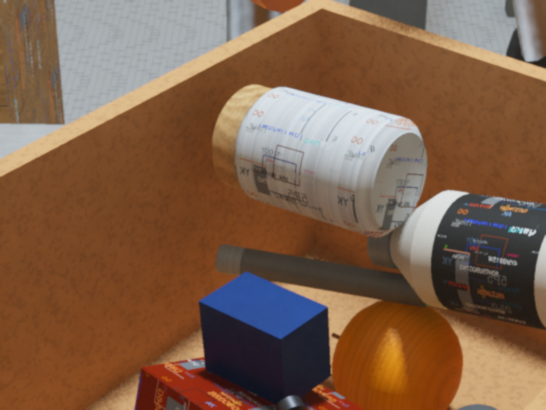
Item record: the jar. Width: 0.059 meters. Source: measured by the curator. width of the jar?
0.059 meters.
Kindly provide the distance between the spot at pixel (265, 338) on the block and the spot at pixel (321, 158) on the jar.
About 0.102 meters.
